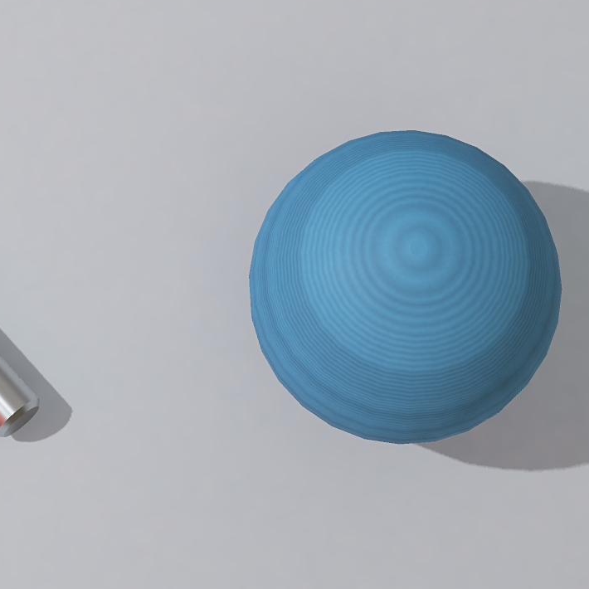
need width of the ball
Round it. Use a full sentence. The ball measures 5cm across.
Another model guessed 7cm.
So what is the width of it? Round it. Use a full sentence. Edge to edge, the ball spans 5cm.
